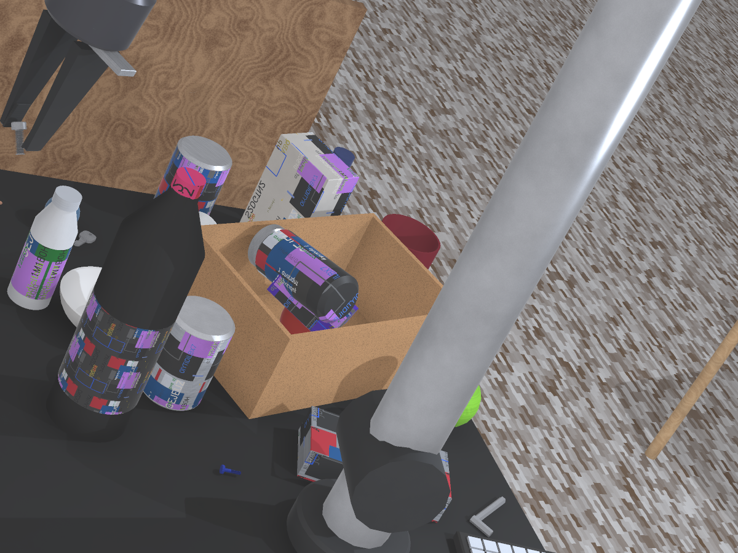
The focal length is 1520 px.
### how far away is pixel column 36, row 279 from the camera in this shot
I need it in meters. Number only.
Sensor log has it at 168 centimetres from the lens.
1.68

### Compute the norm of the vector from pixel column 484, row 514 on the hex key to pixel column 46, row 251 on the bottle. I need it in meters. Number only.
0.58

